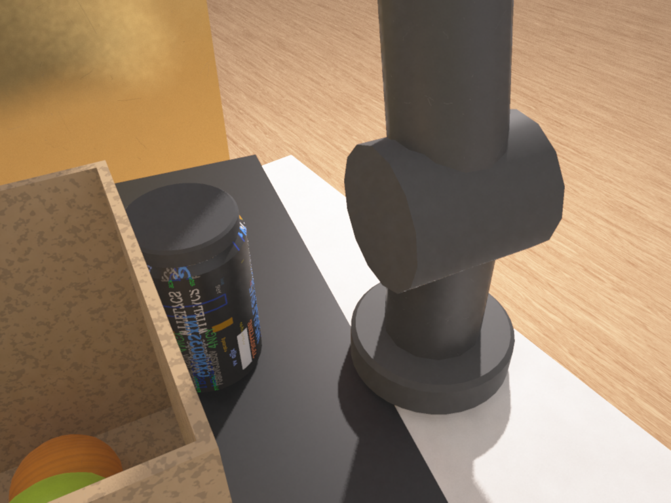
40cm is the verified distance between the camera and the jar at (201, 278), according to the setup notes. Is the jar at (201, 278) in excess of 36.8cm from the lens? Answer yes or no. Yes.
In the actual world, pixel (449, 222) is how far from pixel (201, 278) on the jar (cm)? 16.7
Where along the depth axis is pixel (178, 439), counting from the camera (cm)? 44.4
